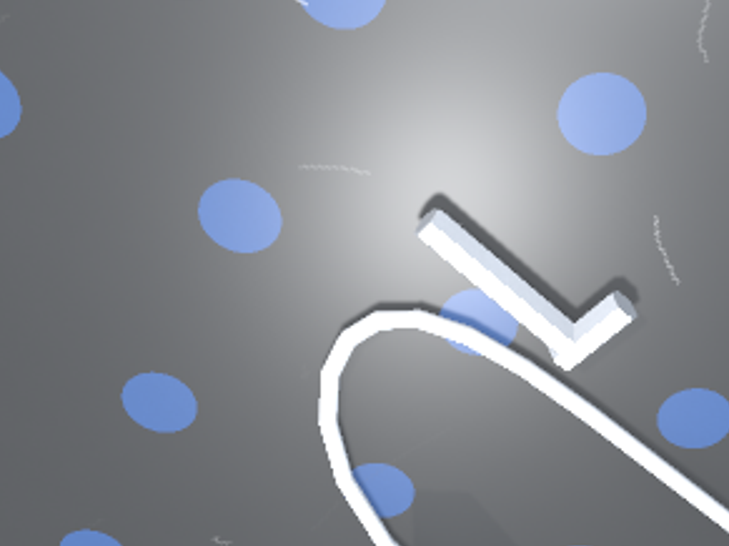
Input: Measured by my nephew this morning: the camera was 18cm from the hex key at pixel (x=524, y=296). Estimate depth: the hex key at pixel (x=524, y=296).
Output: The depth of the hex key at pixel (x=524, y=296) is 18cm.
